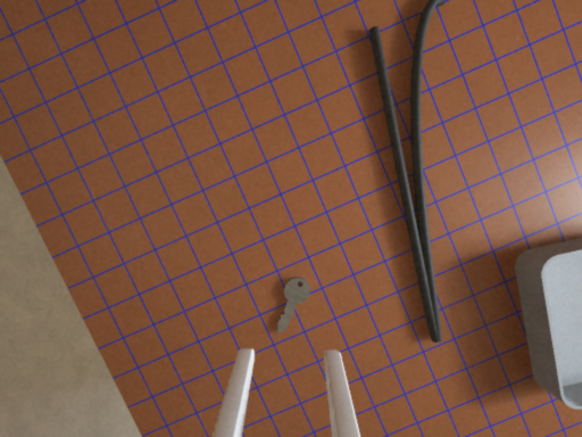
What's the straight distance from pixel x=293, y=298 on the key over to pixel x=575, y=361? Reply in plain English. Between pixel x=293, y=298 on the key and pixel x=575, y=361, the distance is 217 millimetres.
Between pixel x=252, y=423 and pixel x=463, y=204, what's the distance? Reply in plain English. The 3D distance between pixel x=252, y=423 and pixel x=463, y=204 comes to 230 millimetres.
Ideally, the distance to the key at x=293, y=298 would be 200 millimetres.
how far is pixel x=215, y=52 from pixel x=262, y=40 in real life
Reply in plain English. The Euclidean distance from pixel x=262, y=40 to pixel x=215, y=52 measures 34 millimetres.
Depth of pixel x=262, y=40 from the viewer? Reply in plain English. Seen from the camera, pixel x=262, y=40 lies at a depth of 190 millimetres.
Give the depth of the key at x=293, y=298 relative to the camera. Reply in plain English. Relative to the camera, the key at x=293, y=298 sits at a depth of 199 millimetres.
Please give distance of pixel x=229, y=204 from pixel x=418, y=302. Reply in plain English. Going straight from pixel x=229, y=204 to pixel x=418, y=302 covers 159 millimetres.
